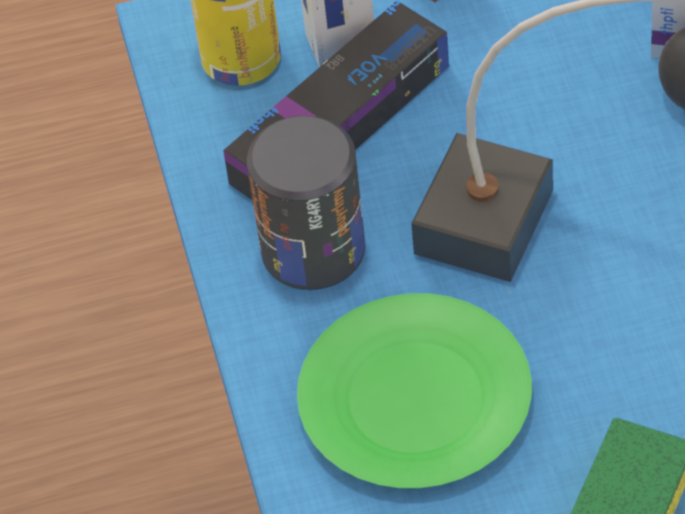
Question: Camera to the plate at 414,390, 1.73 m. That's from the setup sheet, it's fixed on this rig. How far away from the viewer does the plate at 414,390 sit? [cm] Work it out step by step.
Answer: Distance ≈ 173.0 cm (given)
Answer: 173.0 cm
